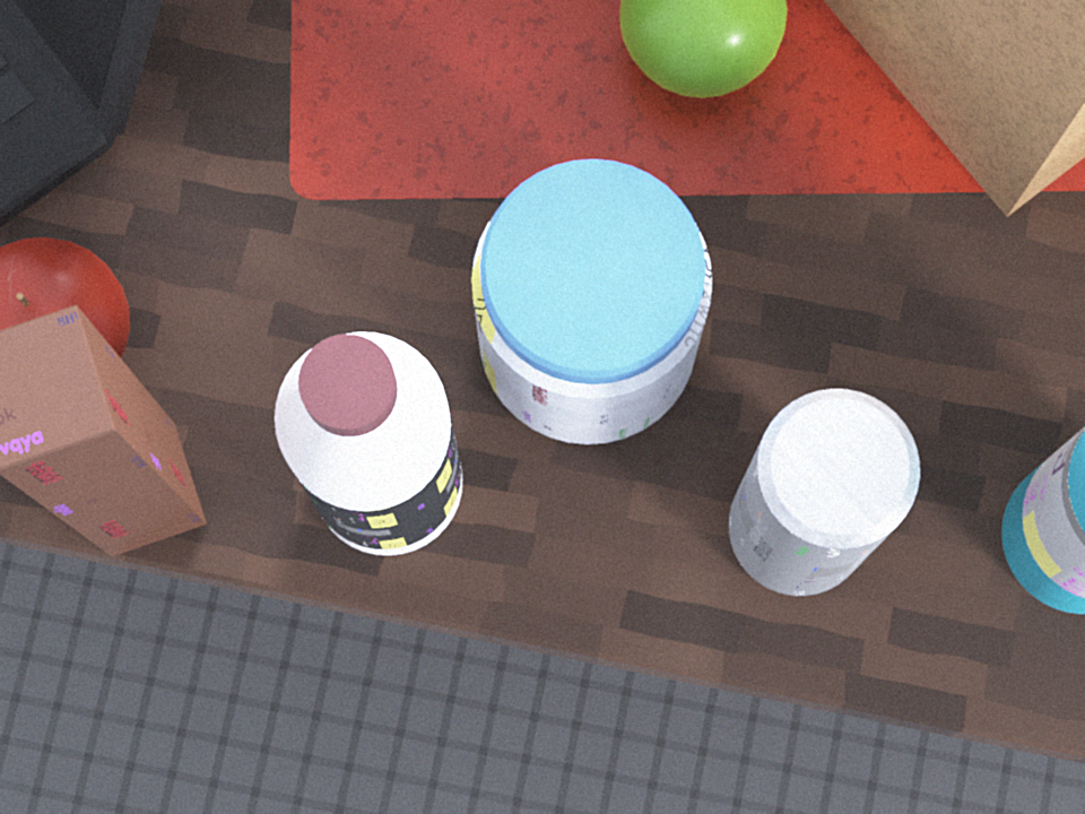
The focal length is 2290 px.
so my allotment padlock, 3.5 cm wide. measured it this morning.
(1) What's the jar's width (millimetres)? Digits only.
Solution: 82
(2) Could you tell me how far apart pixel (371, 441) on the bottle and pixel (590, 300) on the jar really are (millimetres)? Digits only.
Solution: 101
